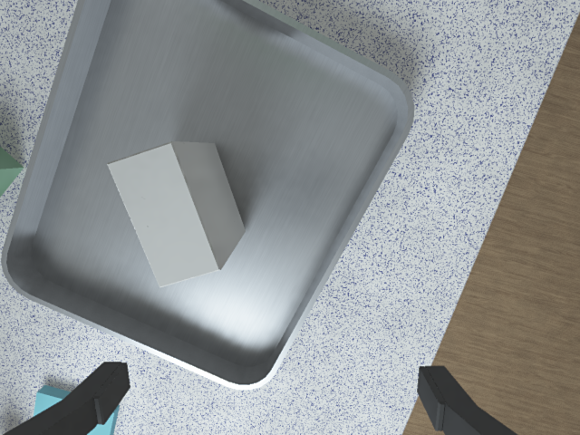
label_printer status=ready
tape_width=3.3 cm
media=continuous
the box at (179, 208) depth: 16.7 cm
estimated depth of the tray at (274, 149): 24.1 cm
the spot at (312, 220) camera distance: 25.2 cm
